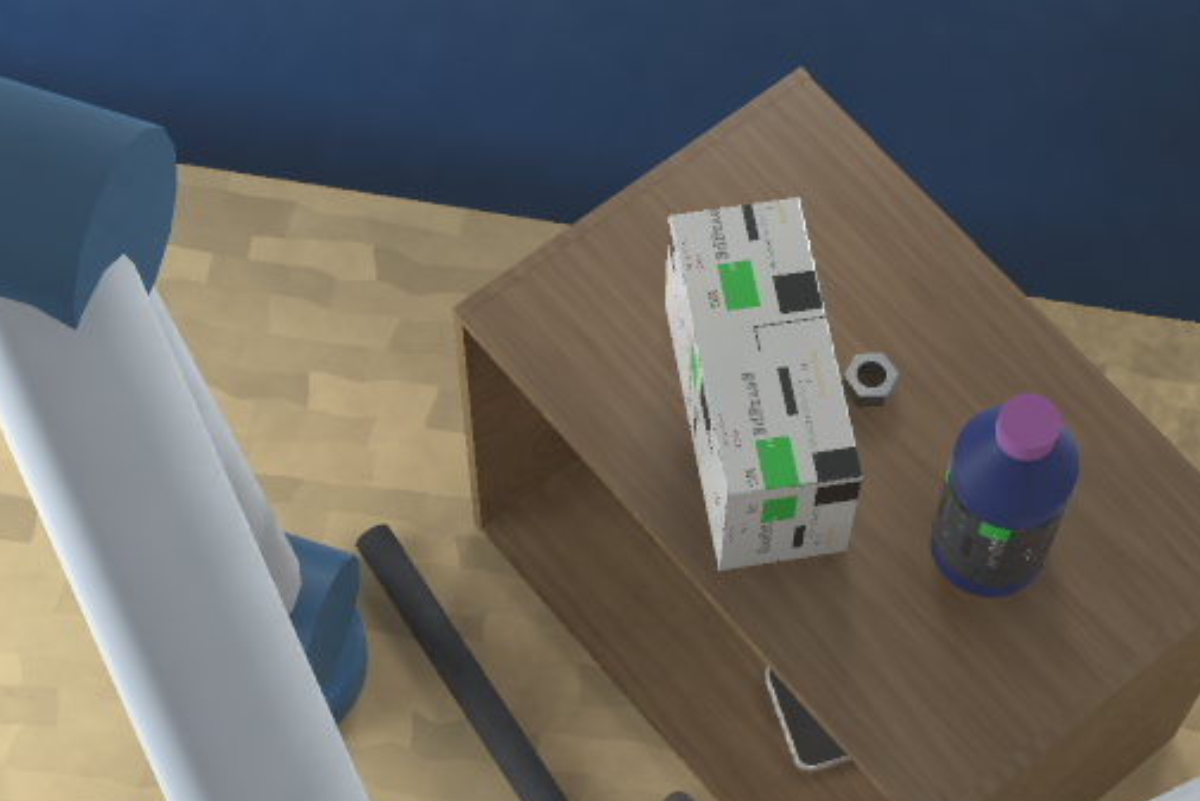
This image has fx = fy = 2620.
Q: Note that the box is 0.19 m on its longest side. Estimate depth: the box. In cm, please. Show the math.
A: Actual span = 19.0 cm (your figure)
Opposite edges: (726, 207), (797, 556)
Span in pixels = √((797 - 726)² + (556 - 207)²) = 356 px
Depth = focal length · actual span / span in pixels = 2620 · 19.0 / 356 = 139.8 cm
